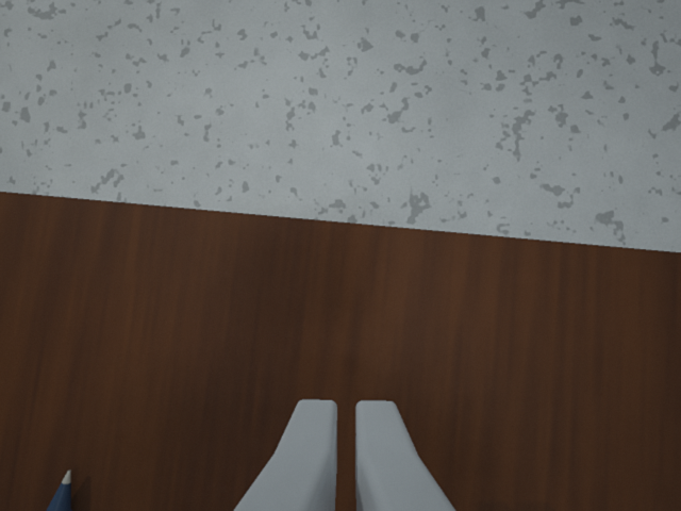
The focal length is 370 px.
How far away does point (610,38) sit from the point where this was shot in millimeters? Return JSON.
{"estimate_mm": 142}
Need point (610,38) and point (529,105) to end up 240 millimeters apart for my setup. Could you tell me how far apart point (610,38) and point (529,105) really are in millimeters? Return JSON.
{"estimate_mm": 41}
